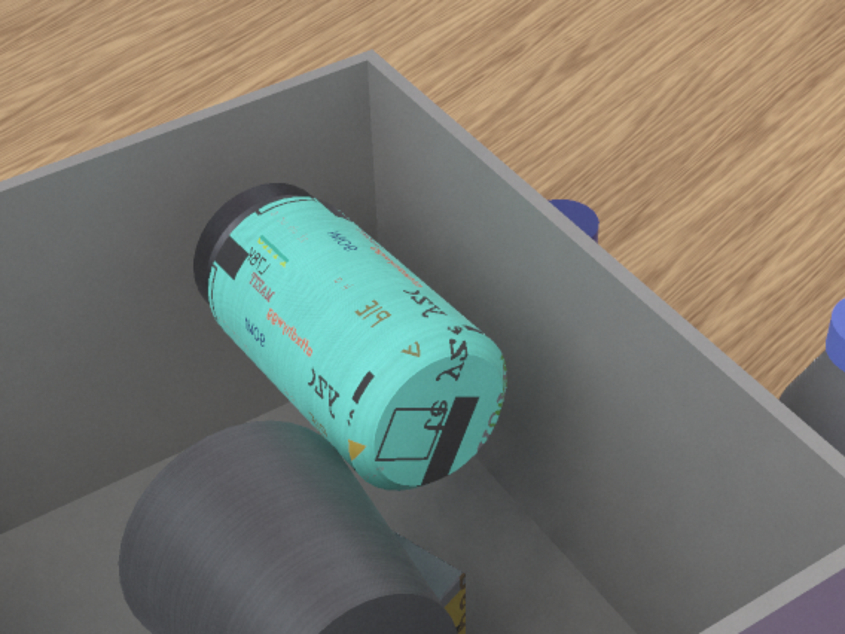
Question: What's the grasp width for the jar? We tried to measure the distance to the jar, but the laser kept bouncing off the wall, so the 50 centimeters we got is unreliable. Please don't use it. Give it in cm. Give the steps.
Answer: Depth ≈ 50.6 cm
Edges: (285, 393), (408, 270)
Size in the image = √((408 - 285)² + (393 - 270)²) = 174 px
Focal length ≈ 1460 px
Physical size = depth · size in the image / focal length = 50.6 · 174 / 1460 = 6.0 cm
